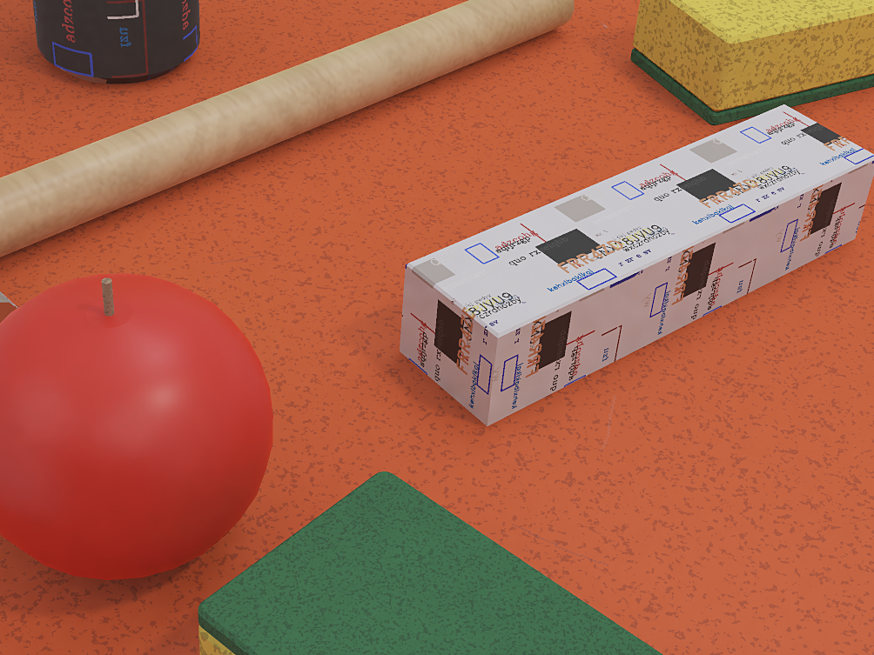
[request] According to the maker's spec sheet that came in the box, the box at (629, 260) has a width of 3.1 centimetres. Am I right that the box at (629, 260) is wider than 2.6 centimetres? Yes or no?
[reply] Yes.
